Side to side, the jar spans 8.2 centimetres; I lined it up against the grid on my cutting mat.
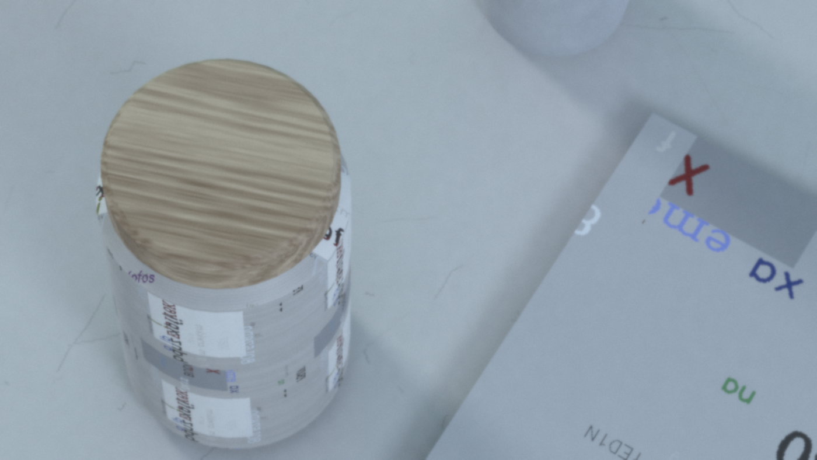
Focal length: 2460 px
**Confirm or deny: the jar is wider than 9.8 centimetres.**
Nope

